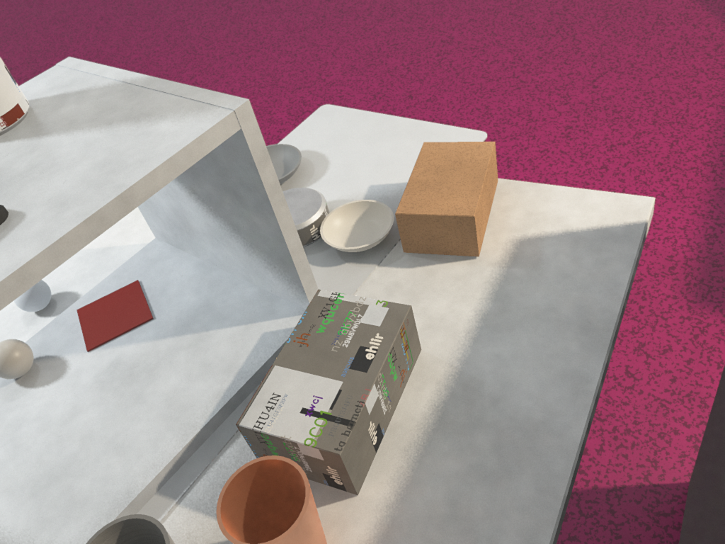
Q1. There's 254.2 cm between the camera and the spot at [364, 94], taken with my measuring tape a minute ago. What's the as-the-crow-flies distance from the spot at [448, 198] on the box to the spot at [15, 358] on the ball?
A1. 54.4 cm

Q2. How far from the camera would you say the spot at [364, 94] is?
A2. 254.2 cm

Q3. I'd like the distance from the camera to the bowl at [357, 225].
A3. 86.3 cm

